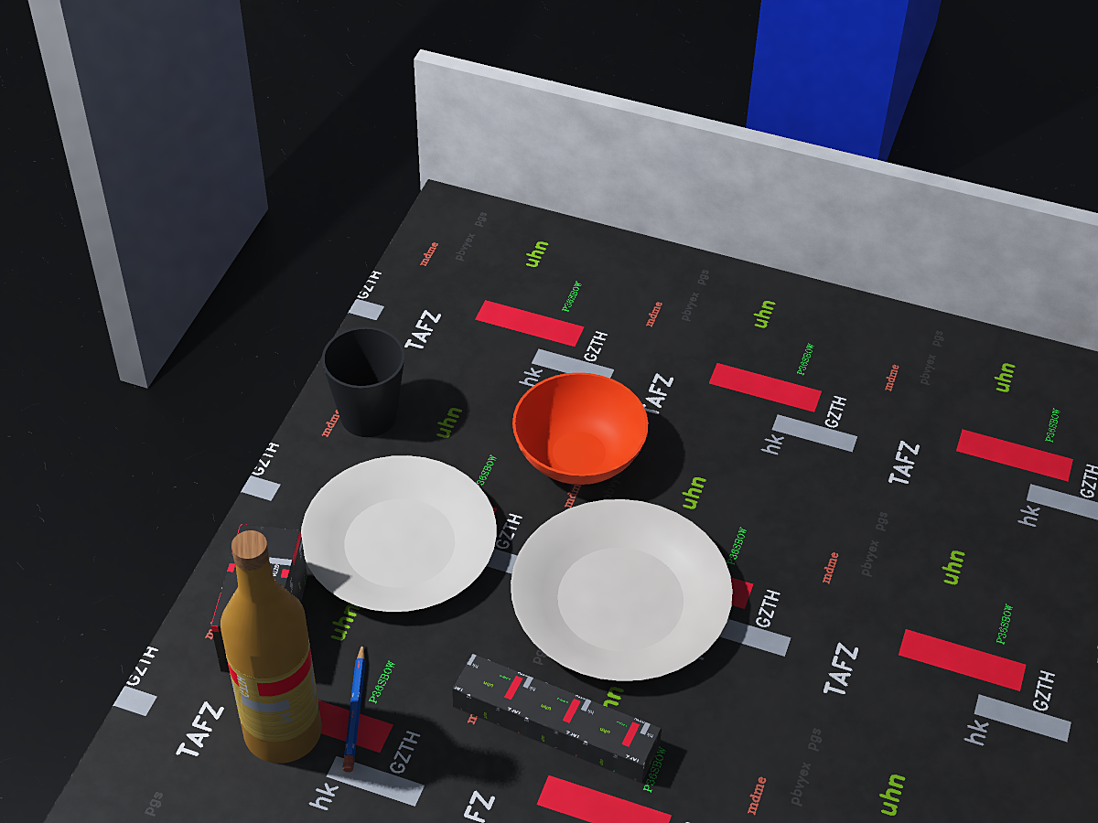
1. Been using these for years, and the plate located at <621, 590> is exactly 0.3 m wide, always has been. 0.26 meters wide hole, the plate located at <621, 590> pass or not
no
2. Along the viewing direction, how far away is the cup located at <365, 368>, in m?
2.77 meters
